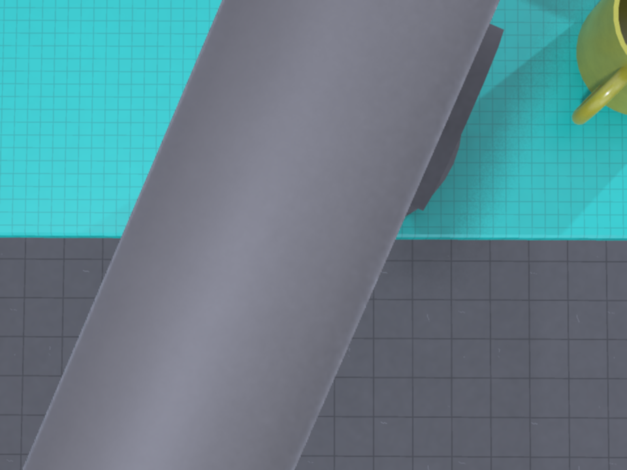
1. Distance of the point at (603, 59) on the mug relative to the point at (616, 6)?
Approx. 0.049 m
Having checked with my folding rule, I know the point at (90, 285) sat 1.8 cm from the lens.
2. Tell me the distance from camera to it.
It looks closer to 1.76 m, so I'd double-check that 1.8 cm.
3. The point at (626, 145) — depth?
Approx. 0.837 m
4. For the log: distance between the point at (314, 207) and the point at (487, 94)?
Approx. 0.503 m
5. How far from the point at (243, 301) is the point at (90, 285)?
Approx. 1.434 m
